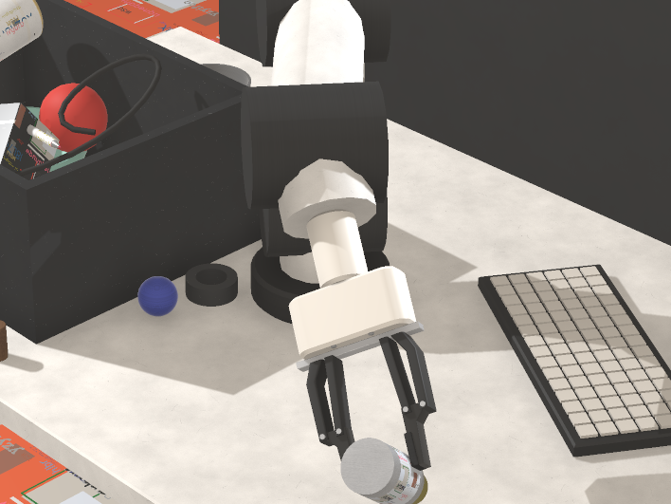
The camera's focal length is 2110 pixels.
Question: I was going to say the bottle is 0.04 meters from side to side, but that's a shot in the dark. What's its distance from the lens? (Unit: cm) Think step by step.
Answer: Real span: about 4.4 cm
Endpoints: (372, 499), (397, 449)
Span in the image = sqrt((397 - 372)^2 + (499 - 449)^2) = 56 px
Distance = focal length * real span / span in the image = 2110 * 4.4 / 56 = 165.8 cm
